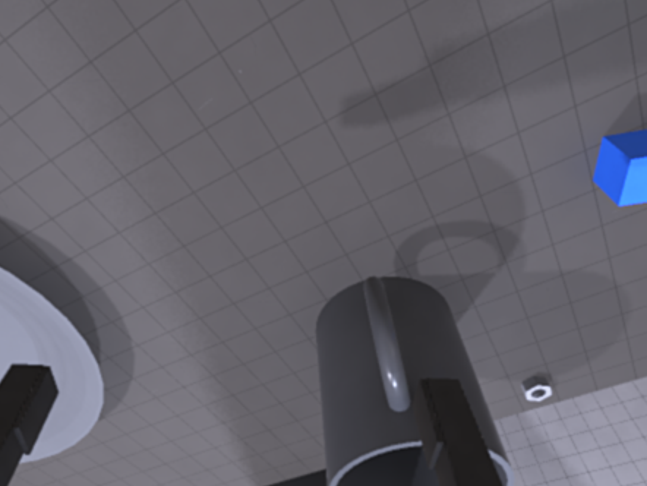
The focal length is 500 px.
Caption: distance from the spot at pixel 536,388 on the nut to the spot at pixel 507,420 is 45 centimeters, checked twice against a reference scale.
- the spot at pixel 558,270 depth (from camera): 30.4 centimeters
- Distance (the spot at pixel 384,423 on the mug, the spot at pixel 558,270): 15 centimeters
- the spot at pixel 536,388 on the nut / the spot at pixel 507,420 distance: 45 centimeters
